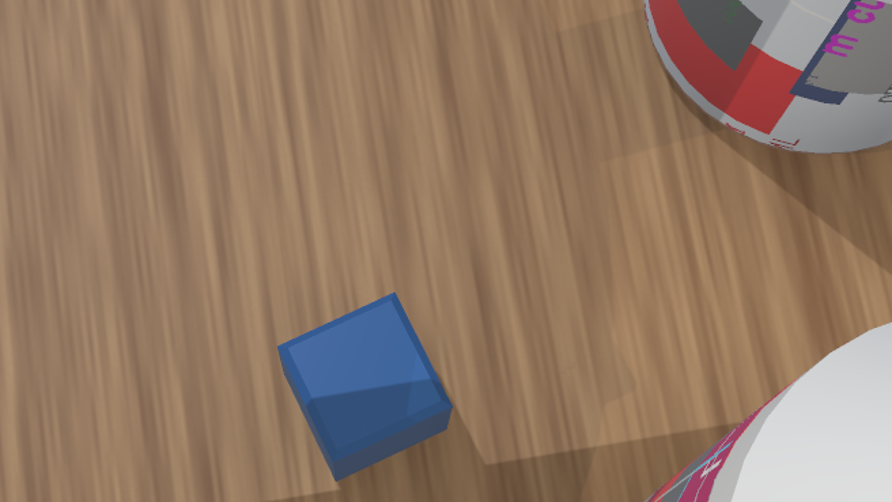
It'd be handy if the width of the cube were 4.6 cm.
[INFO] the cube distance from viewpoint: 23.7 cm.
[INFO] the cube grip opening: 2.3 cm.
